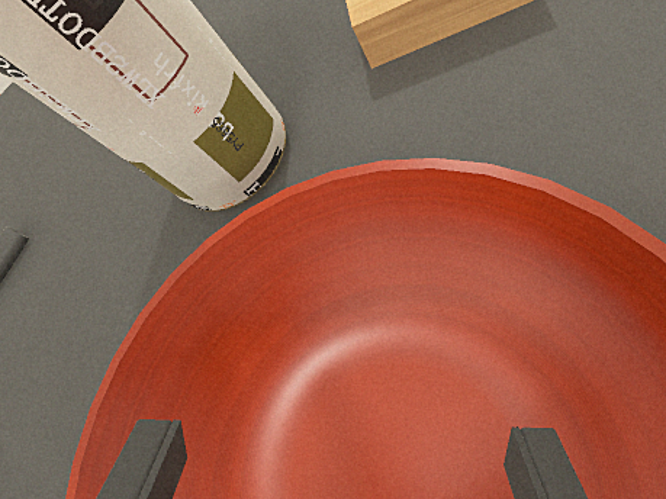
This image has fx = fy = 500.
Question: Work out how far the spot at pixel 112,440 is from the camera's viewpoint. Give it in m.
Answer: I'd estimate 0.139 m.

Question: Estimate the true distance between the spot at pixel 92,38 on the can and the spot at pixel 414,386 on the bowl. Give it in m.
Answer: They're about 0.124 m apart.

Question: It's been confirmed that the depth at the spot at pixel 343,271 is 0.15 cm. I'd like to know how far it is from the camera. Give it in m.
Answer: About 0.15 m, going by the photo. Is 0.15 cm a typo?

